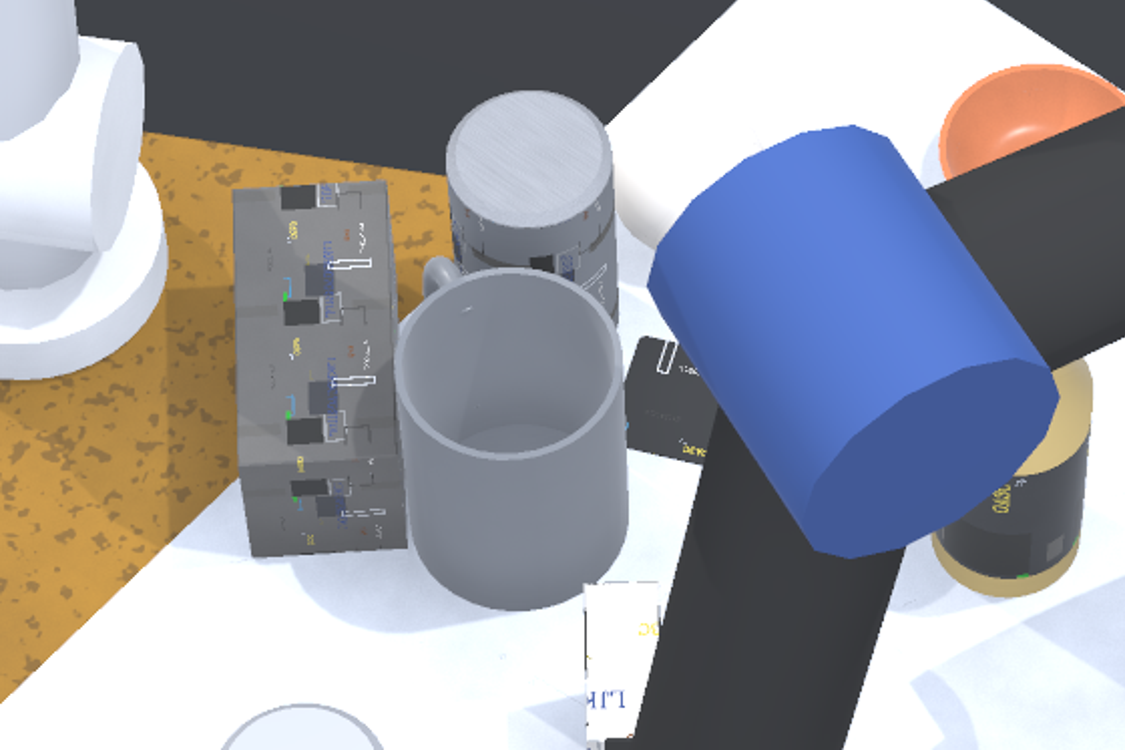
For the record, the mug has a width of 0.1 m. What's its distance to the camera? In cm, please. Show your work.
Physical size ≈ 10.0 cm (your figure)
Endpoints: (403, 436), (623, 427)
Size in pixels = √((623 − 403)² + (436 − 427)²) = 220 px
Focal length ≈ 5300 px
Distance = focal length × physical size ÷ size in pixels = 5300 × 10.0 ÷ 220 = 240.9 cm
